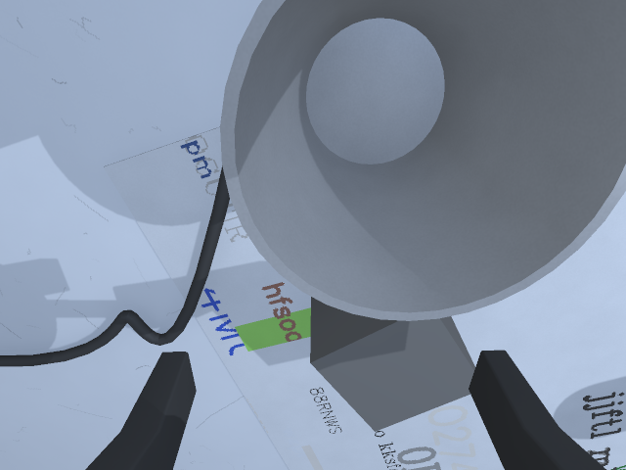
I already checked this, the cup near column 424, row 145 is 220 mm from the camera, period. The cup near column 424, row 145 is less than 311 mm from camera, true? yes
